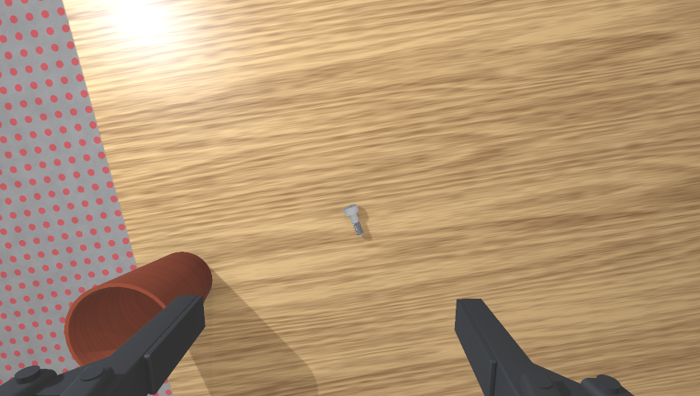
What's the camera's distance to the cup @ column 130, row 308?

0.351 m

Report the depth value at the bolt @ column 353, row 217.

0.375 m

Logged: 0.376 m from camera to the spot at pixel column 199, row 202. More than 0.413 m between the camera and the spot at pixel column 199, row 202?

no

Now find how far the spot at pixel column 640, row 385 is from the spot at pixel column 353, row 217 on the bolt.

0.392 m

